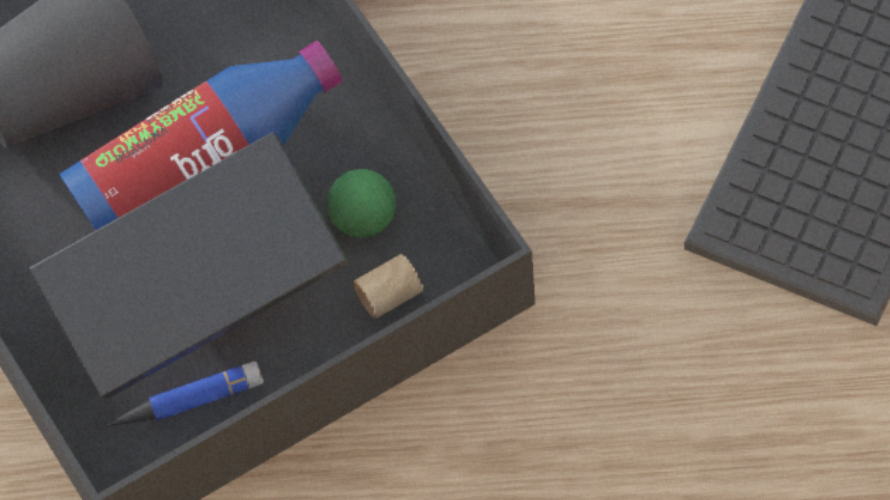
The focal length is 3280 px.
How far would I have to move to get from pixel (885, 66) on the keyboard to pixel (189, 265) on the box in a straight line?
about 0.47 m
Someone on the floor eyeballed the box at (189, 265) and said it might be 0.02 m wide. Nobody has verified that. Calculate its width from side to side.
about 0.09 m
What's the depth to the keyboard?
about 2.09 m
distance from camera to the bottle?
about 1.97 m
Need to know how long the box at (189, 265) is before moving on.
about 0.17 m
